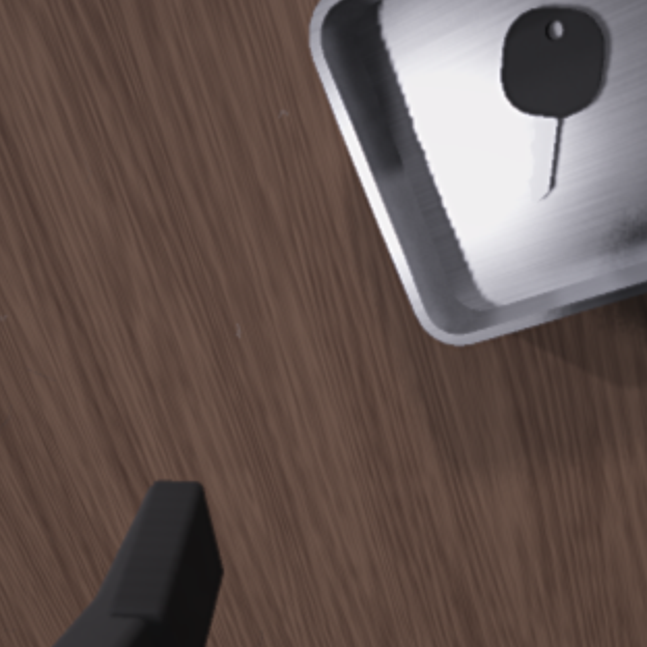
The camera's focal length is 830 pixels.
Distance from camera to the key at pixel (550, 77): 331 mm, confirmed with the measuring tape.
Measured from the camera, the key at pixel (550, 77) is 331 mm away.
